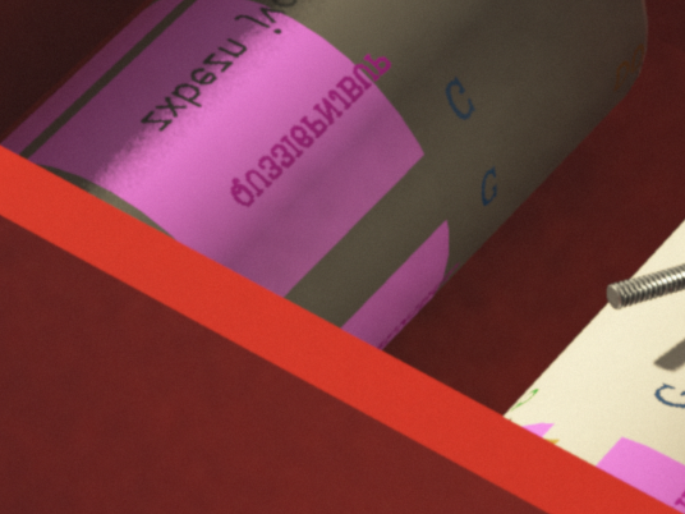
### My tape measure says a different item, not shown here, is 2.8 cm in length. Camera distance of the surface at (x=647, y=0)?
88.8 cm.

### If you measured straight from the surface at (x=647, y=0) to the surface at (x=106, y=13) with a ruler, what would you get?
9.5 cm.

